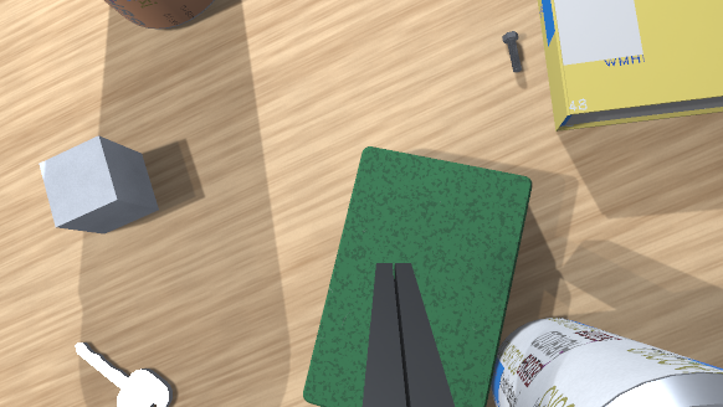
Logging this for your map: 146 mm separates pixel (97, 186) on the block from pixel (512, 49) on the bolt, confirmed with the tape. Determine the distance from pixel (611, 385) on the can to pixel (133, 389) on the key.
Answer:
Approx. 160 mm
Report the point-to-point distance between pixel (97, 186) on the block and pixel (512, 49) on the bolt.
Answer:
146 mm
